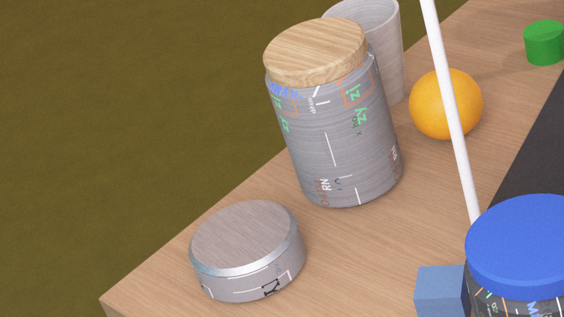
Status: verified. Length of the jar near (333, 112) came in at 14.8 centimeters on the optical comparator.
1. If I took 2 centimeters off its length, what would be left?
It works out to 12.8 centimeters.
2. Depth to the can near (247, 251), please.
That's 77.9 centimeters.
